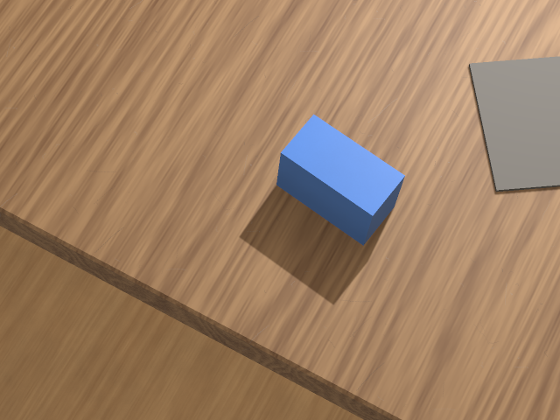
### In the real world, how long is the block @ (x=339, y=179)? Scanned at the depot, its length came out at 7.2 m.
It looks closer to 7.2 centimeters, so I'd double-check that 7.2 m.

